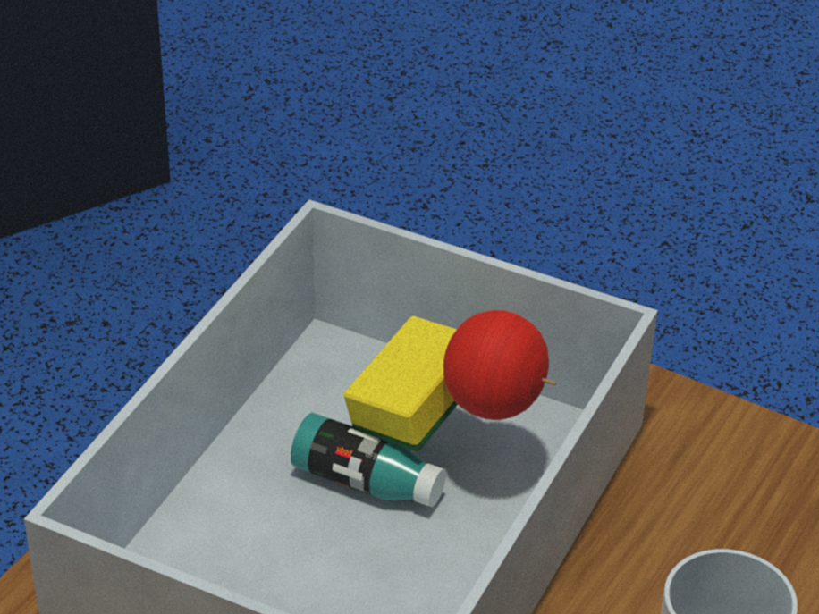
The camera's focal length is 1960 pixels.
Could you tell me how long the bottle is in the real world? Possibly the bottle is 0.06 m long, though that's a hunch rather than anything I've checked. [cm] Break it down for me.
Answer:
Distance from the camera ≈ 147.7 cm
Endpoints: (295, 436), (442, 490)
Apparent span = √((442 − 295)² + (490 − 436)²) = 157 px
Actual span = distance from the camera × apparent span ÷ focal length = 147.7 × 157 ÷ 1960 = 11.8 cm
